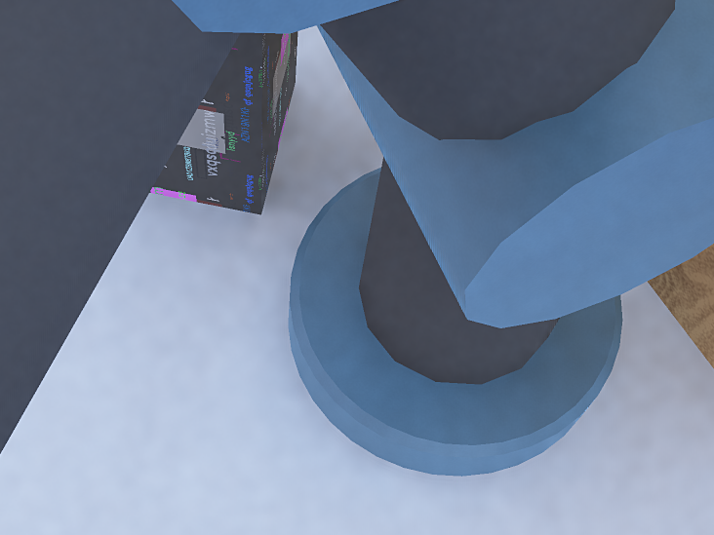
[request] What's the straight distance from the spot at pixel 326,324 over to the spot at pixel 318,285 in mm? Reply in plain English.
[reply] Approximately 19 millimeters.
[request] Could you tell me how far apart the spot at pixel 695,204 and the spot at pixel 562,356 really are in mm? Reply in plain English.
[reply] Roughly 165 millimeters.
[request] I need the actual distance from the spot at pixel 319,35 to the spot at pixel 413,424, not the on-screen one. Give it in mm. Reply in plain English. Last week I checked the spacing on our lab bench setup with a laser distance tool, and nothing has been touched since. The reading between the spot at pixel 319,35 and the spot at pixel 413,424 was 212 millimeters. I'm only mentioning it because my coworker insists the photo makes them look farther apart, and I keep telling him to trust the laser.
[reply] 212 millimeters, as you mentioned.
